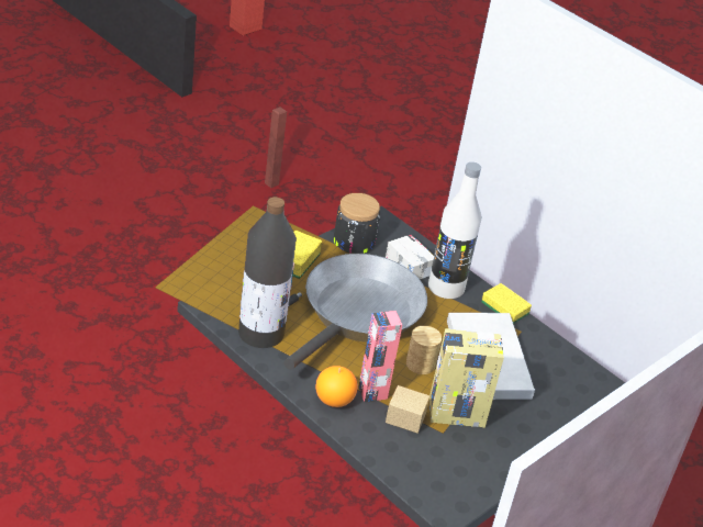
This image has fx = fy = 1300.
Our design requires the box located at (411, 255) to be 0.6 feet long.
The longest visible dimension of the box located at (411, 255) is 0.3 feet.
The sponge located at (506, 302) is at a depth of 8.6 feet.
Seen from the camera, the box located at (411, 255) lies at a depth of 8.7 feet.
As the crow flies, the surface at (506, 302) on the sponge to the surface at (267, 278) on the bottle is 1.8 feet.
